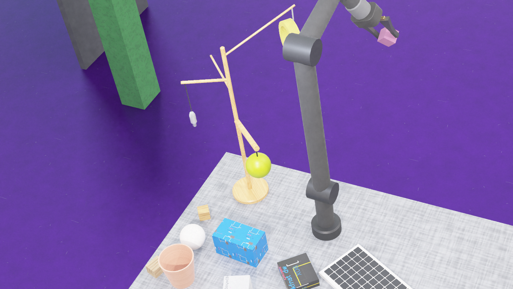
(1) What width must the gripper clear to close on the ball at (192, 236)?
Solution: Measured across, the ball at (192, 236) comes to 0.06 m.
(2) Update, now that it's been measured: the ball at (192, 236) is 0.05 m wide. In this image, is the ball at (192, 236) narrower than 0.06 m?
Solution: yes
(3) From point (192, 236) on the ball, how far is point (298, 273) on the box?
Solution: Between point (192, 236) on the ball and point (298, 273) on the box, the distance is 0.22 m.
